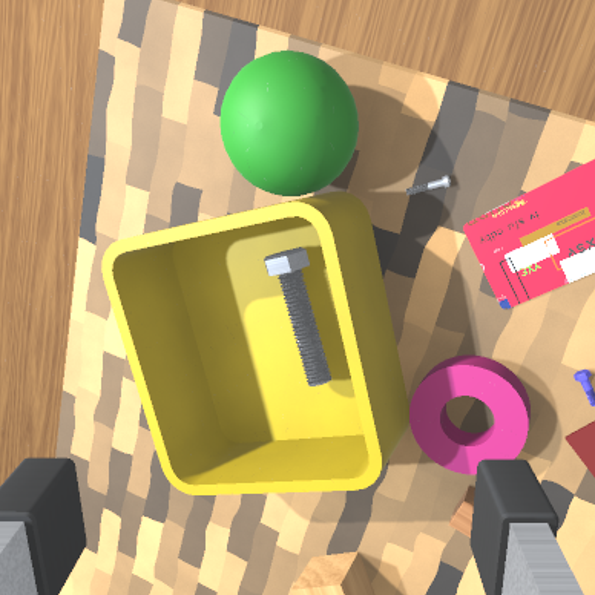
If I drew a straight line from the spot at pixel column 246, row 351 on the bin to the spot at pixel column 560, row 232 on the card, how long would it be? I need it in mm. 211 mm
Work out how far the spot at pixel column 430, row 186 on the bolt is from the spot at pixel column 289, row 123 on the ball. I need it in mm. 91 mm
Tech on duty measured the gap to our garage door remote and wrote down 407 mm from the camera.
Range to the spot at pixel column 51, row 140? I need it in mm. 1500 mm
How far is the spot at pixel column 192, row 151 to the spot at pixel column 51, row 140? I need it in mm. 1200 mm
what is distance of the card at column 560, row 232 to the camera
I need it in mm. 345 mm
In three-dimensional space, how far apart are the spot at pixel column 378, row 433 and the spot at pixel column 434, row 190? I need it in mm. 139 mm
